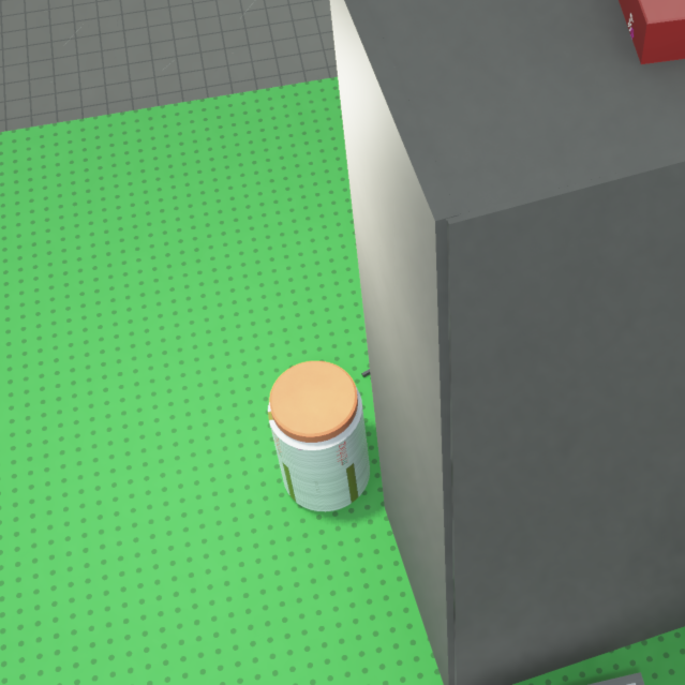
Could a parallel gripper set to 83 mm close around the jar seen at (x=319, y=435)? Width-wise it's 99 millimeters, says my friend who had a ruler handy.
no

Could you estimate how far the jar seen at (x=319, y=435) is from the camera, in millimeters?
1478 mm

